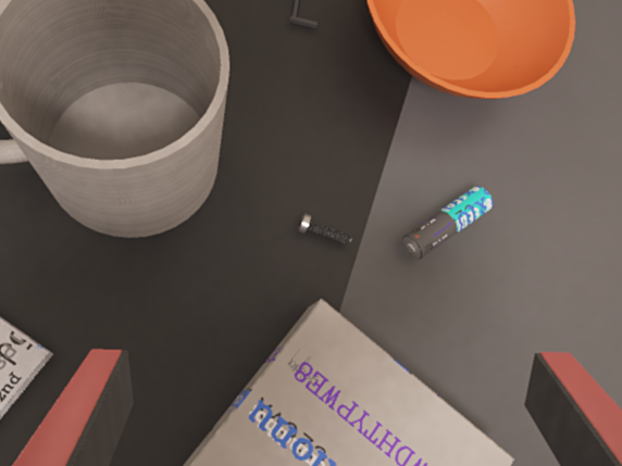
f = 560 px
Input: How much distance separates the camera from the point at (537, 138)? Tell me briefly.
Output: The scene depth at the point at (537, 138) is 32.3 centimetres.
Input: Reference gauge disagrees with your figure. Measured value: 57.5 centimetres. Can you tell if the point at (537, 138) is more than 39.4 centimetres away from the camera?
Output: Yes
